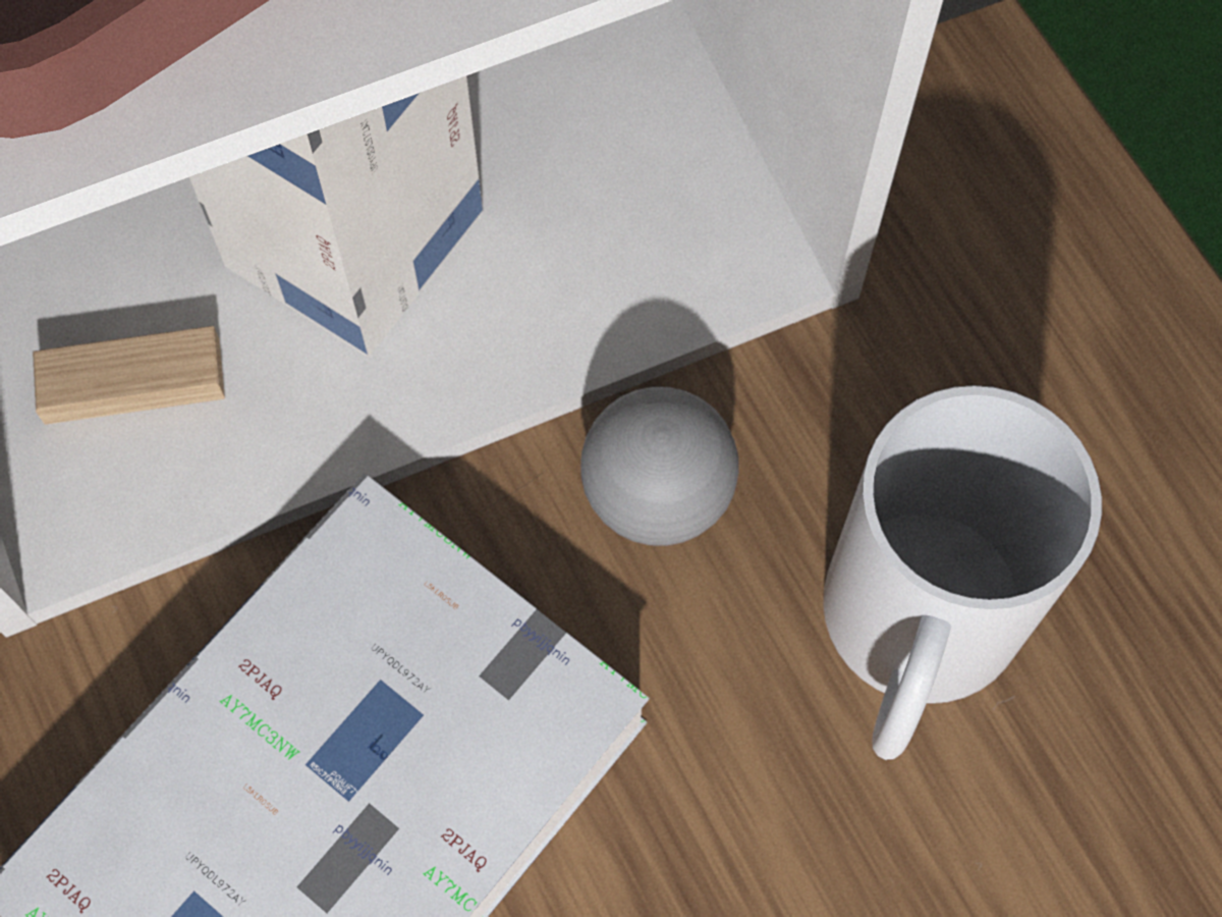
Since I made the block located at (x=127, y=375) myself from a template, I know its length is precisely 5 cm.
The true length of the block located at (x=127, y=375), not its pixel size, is 5 cm.
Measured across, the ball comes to 4 cm.
